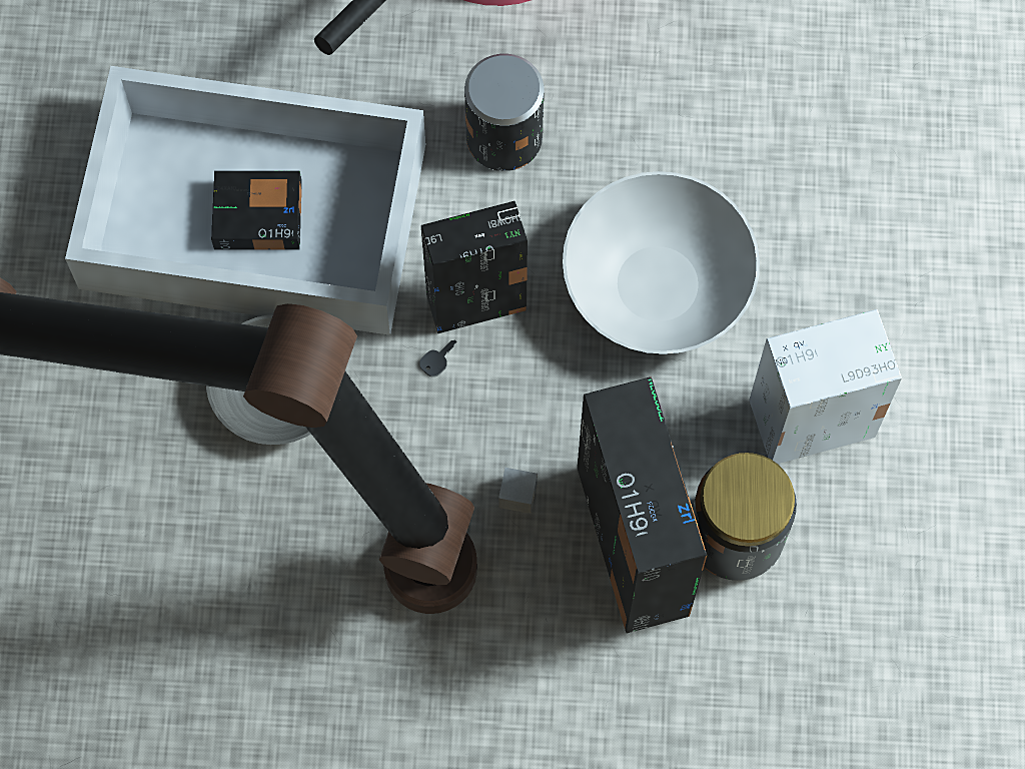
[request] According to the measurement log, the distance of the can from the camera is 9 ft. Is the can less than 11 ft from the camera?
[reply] yes
